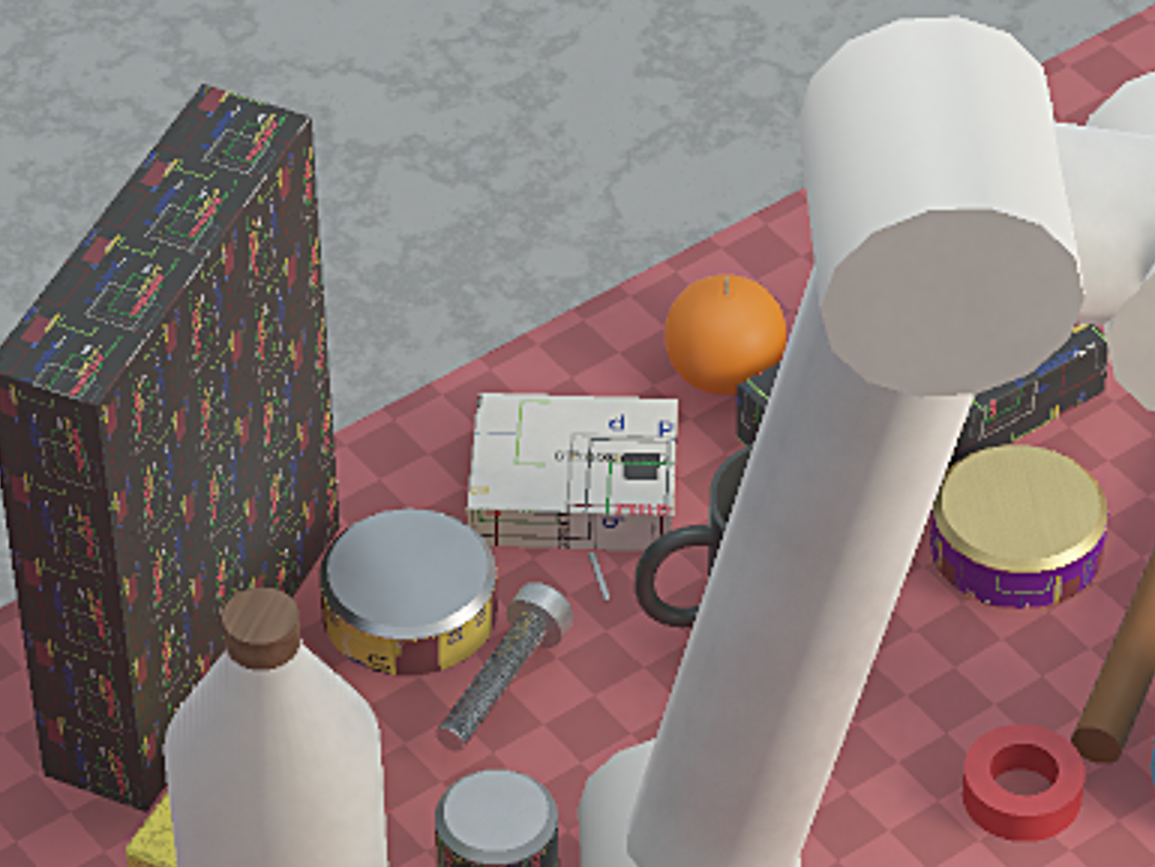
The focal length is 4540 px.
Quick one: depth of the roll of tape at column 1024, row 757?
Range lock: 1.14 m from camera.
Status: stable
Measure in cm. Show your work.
Depth = 114.0 cm (from the question)
Answer: 114.0 cm
